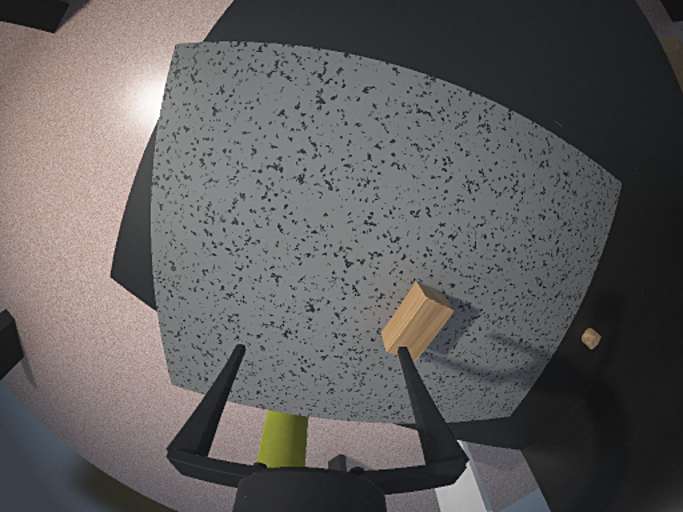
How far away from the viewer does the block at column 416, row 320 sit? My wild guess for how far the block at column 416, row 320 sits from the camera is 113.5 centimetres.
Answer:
21.9 centimetres.
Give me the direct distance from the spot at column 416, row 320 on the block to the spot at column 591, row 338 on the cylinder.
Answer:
30.7 centimetres.
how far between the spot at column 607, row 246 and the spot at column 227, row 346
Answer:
47.3 centimetres.
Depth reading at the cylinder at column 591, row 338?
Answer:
26.8 centimetres.
